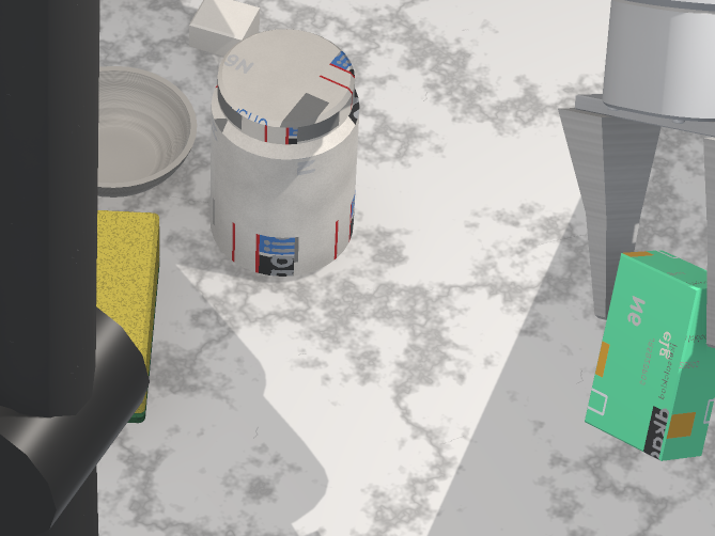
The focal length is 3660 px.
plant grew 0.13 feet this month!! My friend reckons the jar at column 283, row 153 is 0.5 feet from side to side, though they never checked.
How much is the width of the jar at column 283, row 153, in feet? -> About 0.2 feet.
